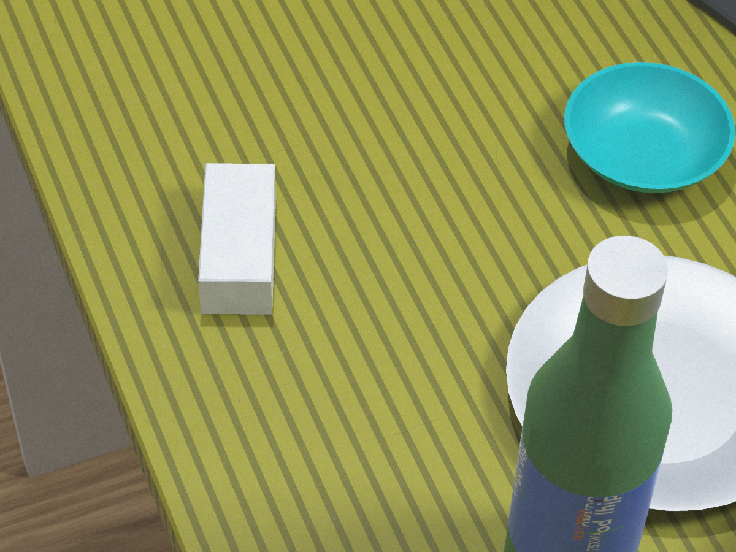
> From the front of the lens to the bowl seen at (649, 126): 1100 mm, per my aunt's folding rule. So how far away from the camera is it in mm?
1100
